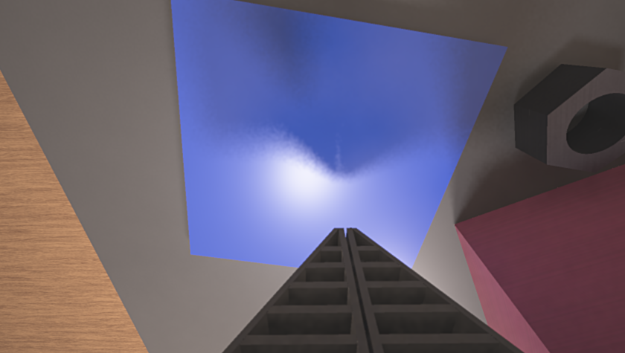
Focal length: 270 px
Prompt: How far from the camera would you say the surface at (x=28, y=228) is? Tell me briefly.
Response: Close to 127.8 cm.

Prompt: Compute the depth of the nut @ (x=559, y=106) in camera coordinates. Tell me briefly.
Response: Estimated at 8.5 cm.

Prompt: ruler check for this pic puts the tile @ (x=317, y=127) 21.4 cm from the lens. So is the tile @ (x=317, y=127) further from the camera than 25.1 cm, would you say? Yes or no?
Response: No

